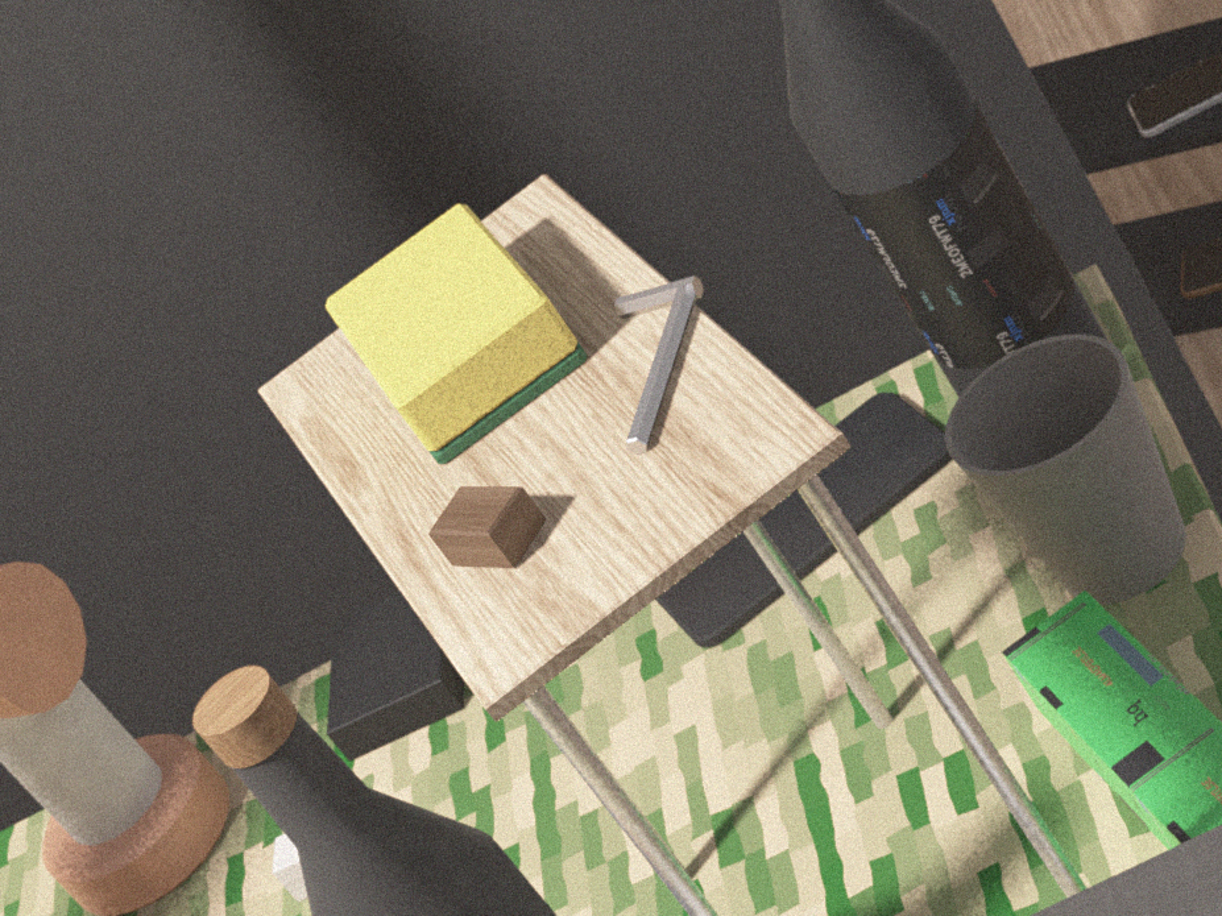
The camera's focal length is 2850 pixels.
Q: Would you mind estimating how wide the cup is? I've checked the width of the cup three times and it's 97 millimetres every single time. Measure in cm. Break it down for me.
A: Actual size = 9.7 cm (as stated)
Answer: 9.7 cm
